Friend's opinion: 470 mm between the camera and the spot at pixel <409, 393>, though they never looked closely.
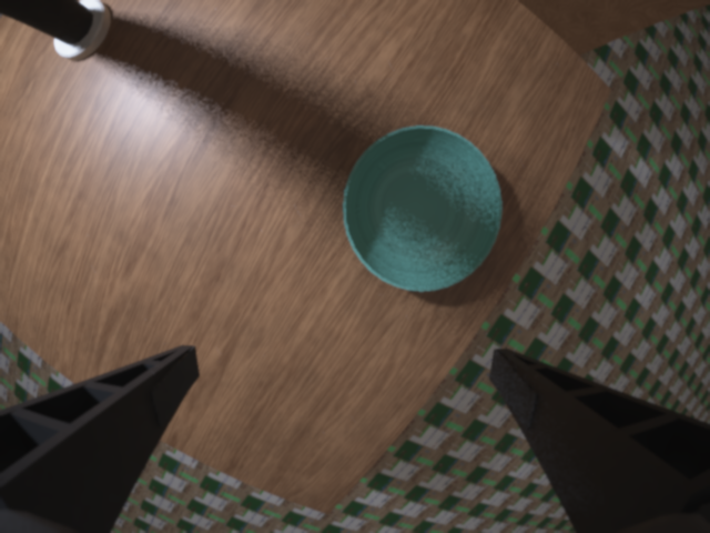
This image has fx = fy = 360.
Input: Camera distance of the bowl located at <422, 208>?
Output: Roughly 416 mm.
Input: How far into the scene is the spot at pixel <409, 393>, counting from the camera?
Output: Roughly 471 mm.
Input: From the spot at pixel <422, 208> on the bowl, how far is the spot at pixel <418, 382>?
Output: Roughly 232 mm.
